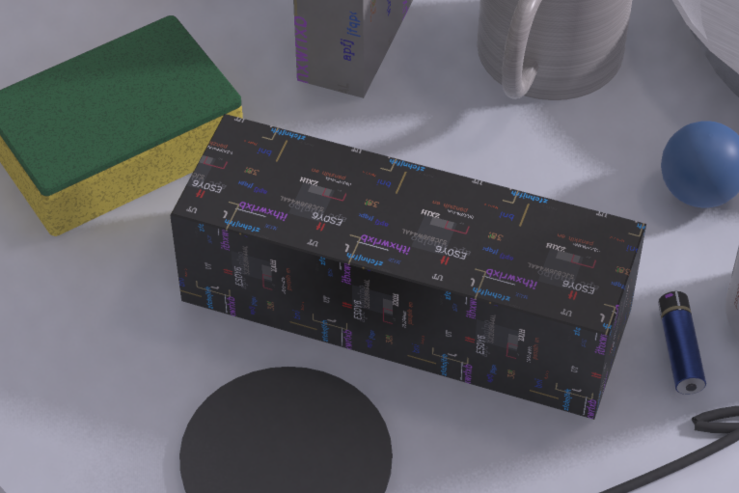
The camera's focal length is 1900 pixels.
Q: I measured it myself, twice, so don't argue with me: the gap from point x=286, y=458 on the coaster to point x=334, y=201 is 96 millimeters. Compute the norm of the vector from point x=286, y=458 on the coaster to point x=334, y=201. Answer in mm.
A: 96
